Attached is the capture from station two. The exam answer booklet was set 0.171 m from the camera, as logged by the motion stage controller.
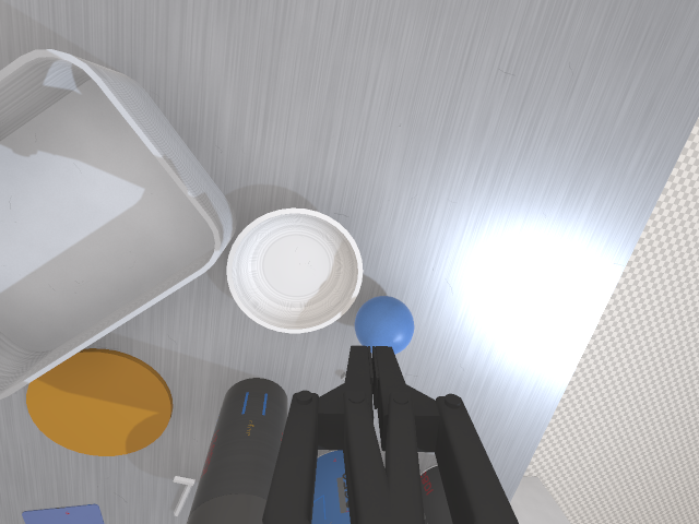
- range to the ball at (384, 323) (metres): 0.206
